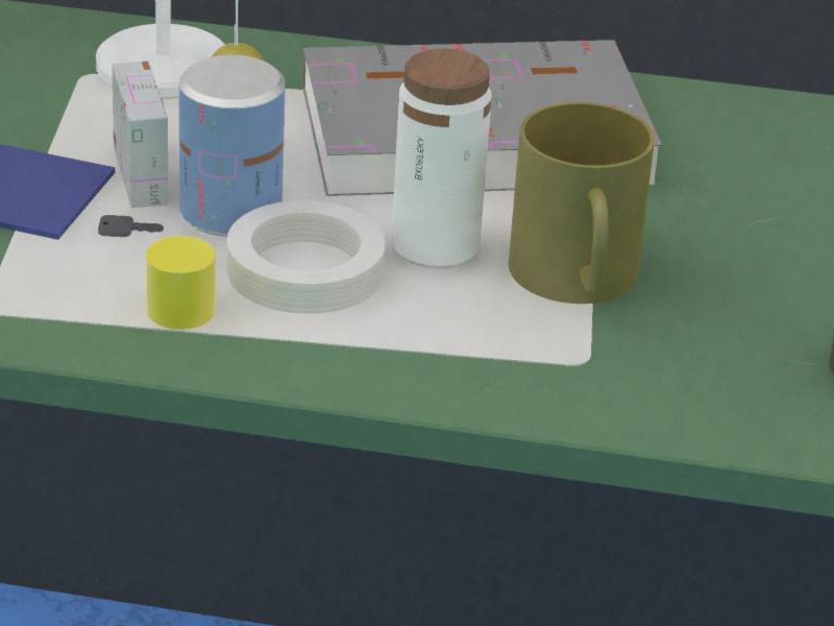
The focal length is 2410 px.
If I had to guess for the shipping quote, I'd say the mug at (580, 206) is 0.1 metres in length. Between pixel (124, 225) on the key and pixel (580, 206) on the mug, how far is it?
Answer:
0.33 metres
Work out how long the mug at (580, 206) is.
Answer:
0.14 metres
